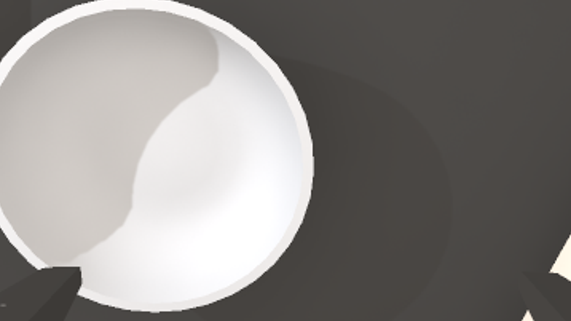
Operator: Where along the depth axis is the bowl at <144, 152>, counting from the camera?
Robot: about 19.3 cm
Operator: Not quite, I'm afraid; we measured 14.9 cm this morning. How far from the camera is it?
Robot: 14.9 cm
